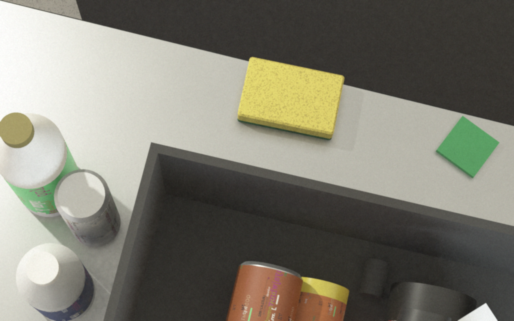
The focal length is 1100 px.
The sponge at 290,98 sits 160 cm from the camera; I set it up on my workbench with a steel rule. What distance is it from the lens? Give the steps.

Depth = 160.0 cm (from the question)
There's nothing to calculate: the depth is 160.0 cm.
